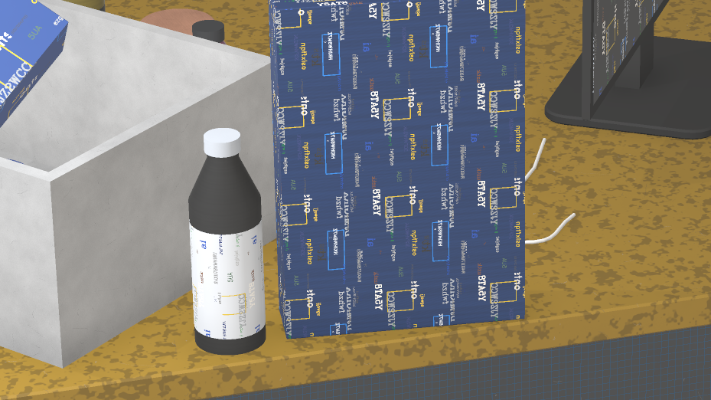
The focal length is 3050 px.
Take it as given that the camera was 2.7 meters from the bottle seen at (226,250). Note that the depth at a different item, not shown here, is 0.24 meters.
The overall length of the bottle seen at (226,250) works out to 0.21 meters.
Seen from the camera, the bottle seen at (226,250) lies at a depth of 2.7 meters.
